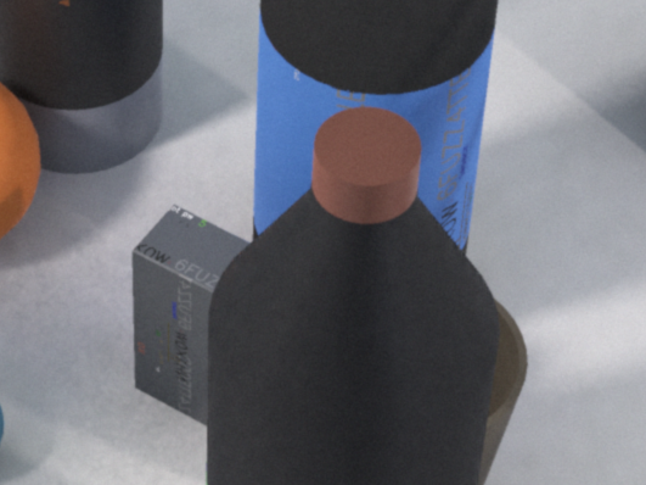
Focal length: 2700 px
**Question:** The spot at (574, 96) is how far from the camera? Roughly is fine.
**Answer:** 120 centimeters.

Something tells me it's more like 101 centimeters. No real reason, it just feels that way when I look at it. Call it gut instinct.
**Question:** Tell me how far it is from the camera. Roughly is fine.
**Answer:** 120 centimeters.

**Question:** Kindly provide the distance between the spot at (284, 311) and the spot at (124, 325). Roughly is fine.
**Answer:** 34 centimeters.

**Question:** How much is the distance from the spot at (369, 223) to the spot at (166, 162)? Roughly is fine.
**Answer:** 42 centimeters.

